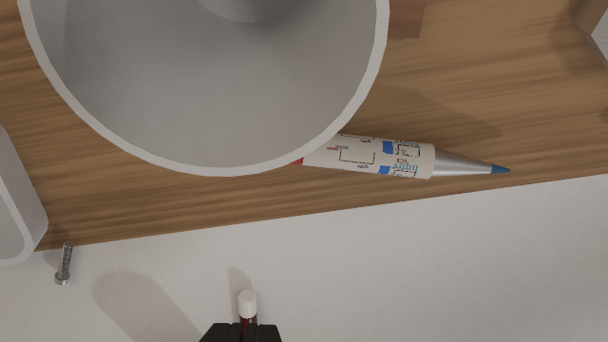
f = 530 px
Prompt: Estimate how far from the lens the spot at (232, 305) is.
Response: roughly 31.2 cm

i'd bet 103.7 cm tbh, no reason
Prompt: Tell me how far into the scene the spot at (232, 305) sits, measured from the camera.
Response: roughly 31.2 cm

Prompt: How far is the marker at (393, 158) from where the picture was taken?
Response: roughly 23.6 cm

